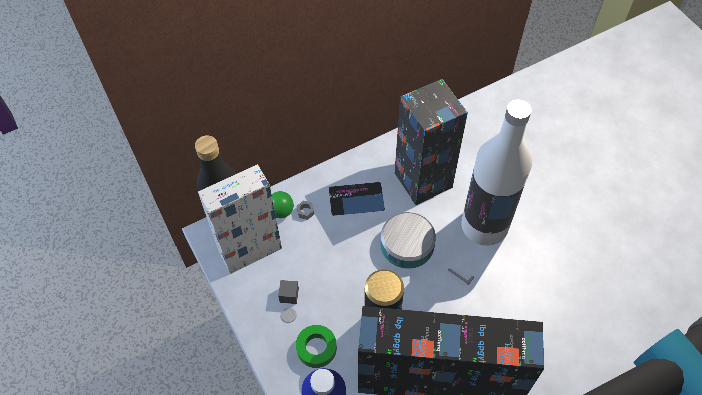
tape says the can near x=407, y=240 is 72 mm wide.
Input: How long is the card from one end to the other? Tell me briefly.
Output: 73 mm.
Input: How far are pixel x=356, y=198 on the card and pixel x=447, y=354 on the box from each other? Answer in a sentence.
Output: I get 330 mm.
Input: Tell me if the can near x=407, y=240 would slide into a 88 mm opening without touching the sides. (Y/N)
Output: Y
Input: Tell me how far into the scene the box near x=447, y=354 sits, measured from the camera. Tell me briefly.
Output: Depth: 792 mm.
